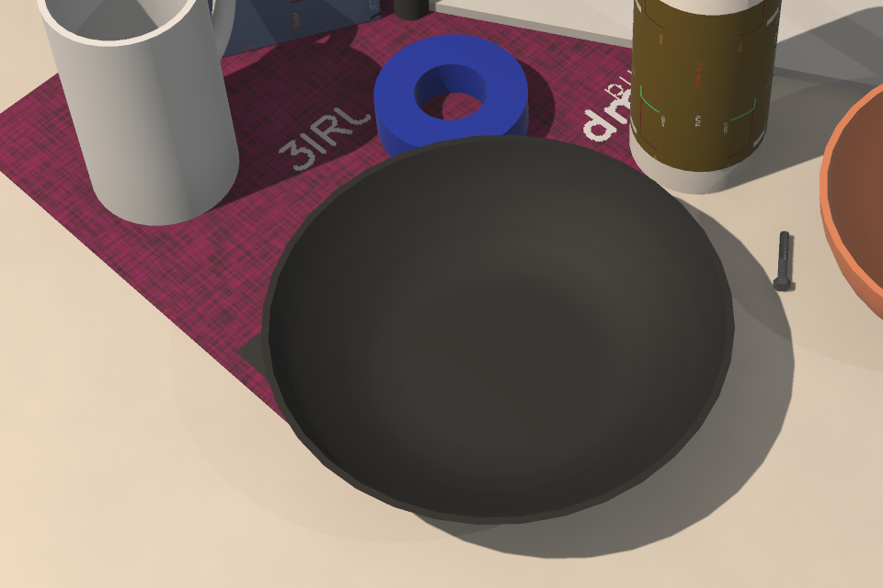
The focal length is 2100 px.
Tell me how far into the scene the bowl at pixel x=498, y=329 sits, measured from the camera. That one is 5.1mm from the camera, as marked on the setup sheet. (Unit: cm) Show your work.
5.1mm can't be right, so I'll go by the picture.
Real size ~ 18.4 cm
Endpoints: (261, 329), (734, 329)
Size in the image = 734 - 261 = 473 px
Distance = focal length * real size / size in the image = 2100 * 18.4 / 473 = 81.7 cm
